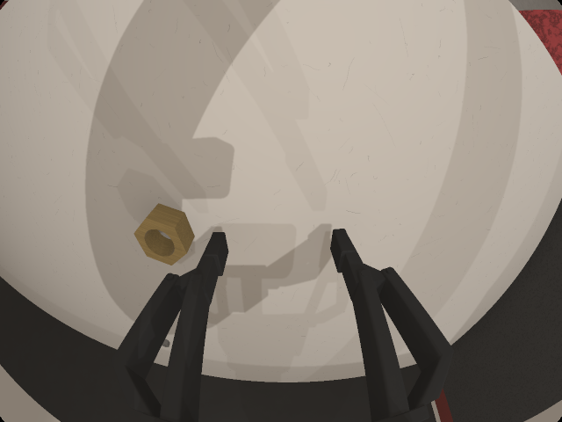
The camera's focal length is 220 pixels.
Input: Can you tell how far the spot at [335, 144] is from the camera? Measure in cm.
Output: about 12.6 cm
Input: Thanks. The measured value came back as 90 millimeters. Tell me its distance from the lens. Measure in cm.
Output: 9 cm
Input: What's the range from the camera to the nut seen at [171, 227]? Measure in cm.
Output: about 9.3 cm
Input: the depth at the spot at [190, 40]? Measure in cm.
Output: about 6.4 cm
